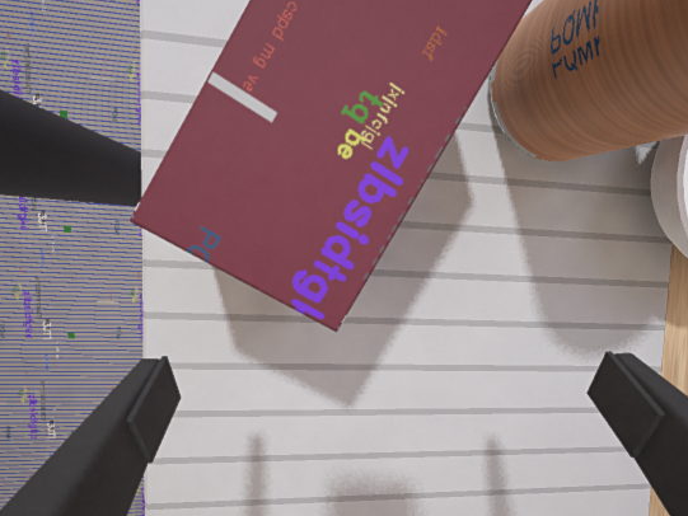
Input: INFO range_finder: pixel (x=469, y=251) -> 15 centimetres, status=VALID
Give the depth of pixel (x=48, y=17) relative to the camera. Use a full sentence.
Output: Seen from the camera, pixel (x=48, y=17) lies at a depth of 67 centimetres.
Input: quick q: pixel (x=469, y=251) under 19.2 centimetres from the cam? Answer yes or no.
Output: Yes
